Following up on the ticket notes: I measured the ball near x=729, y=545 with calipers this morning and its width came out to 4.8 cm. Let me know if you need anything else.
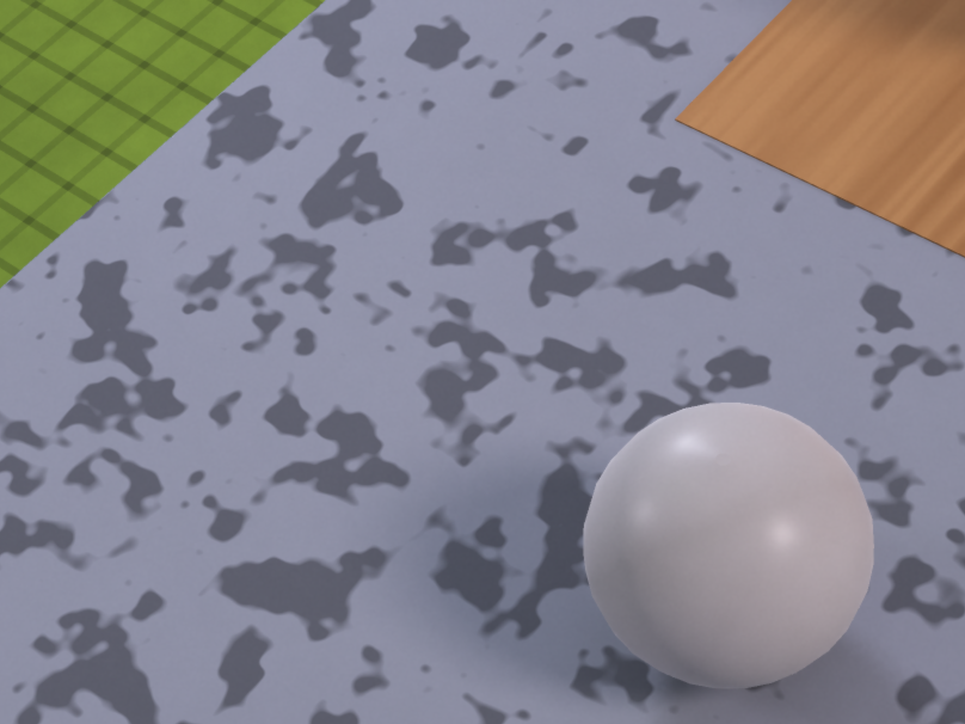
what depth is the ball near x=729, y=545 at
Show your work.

Real span ≈ 4.8 cm (your figure)
Edge pixels: (627, 444), (830, 648)
Span in pixels = √((830 − 627)² + (648 − 444)²) = 288 px
Focal length ≈ 2540 px
Depth = focal length × real span / span in pixels = 2540 × 4.8 / 288 = 42.3 cm
